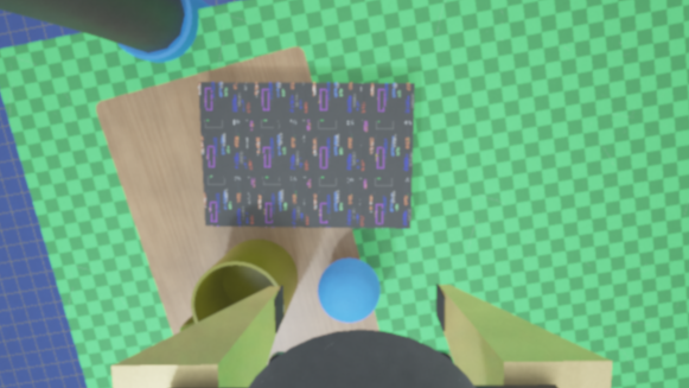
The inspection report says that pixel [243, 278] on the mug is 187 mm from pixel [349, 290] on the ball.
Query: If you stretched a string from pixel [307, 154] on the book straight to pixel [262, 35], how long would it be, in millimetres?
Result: It comes to 184 mm.
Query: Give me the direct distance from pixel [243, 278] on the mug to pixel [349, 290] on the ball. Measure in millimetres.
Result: The answer is 187 mm.
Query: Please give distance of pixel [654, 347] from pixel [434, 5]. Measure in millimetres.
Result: It comes to 622 mm.
